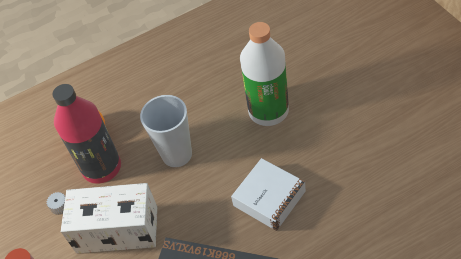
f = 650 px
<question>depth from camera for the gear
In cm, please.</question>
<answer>Approximately 100 cm.</answer>
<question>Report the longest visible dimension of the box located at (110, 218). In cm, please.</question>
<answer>Approximately 13.7 cm.</answer>
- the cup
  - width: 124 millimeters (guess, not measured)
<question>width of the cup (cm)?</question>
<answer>Approximately 6.2 cm.</answer>
